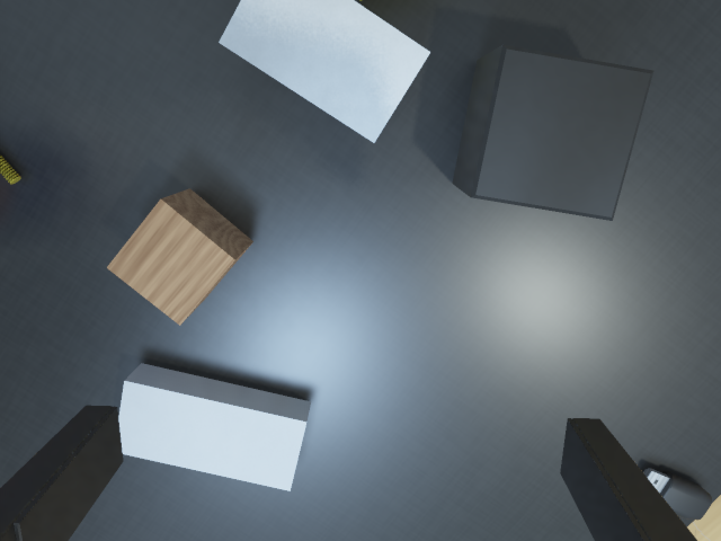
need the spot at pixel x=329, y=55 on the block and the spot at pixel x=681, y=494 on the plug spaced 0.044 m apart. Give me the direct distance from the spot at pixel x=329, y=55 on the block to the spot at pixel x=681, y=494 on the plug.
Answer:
0.232 m
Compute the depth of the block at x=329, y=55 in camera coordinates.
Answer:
0.186 m
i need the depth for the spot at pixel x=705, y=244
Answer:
0.232 m
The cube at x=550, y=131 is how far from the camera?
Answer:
0.178 m
